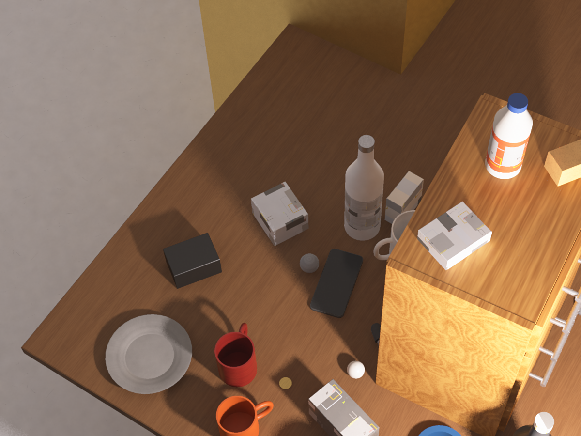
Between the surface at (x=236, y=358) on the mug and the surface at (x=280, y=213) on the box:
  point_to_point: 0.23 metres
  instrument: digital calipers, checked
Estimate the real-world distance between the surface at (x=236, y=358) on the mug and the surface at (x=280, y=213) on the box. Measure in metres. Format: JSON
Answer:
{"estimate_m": 0.23}
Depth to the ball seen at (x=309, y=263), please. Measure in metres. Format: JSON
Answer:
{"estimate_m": 1.6}
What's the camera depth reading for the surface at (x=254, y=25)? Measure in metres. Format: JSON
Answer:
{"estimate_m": 1.95}
